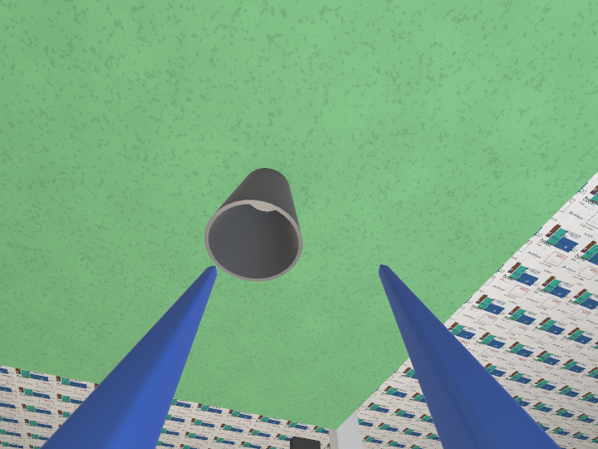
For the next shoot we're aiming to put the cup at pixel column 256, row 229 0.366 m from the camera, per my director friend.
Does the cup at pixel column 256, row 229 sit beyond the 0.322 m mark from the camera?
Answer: No
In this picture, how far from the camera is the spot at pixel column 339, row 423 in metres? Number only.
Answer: 0.552
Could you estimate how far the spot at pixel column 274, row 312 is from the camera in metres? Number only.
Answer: 0.384
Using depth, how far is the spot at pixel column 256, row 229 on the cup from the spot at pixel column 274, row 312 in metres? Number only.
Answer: 0.168
